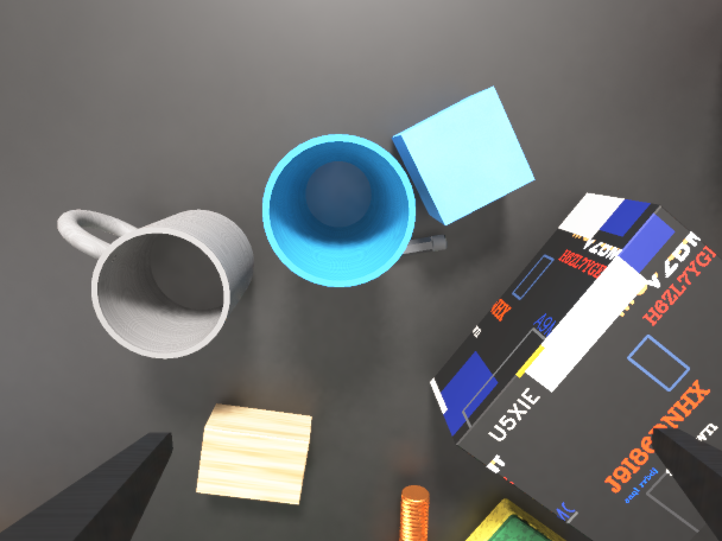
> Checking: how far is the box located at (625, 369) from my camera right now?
30.3 cm
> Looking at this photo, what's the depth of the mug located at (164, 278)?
36.7 cm
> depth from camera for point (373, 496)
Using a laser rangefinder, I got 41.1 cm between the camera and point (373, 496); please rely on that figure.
41.1 cm
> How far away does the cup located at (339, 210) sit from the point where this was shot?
36.3 cm
